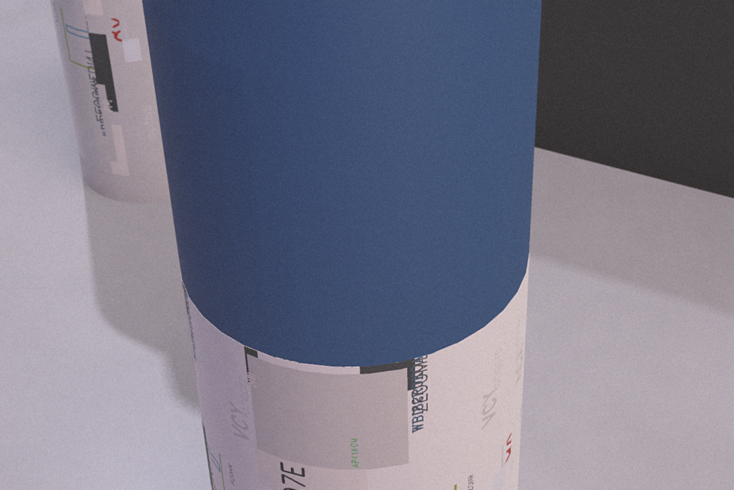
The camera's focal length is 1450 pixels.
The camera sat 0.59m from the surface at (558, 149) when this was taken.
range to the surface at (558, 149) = 0.59m
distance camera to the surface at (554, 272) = 0.532m
